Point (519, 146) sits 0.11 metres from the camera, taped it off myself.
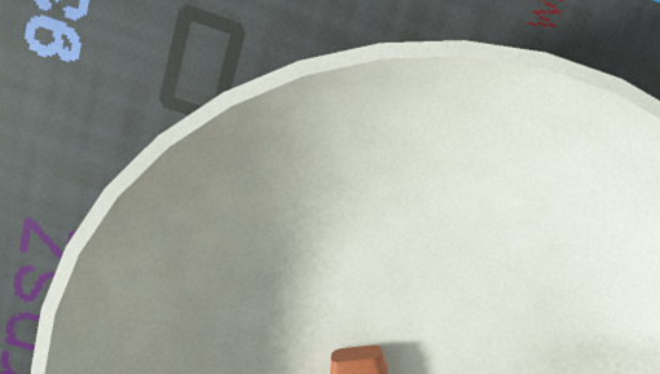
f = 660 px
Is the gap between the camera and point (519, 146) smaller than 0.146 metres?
Yes.

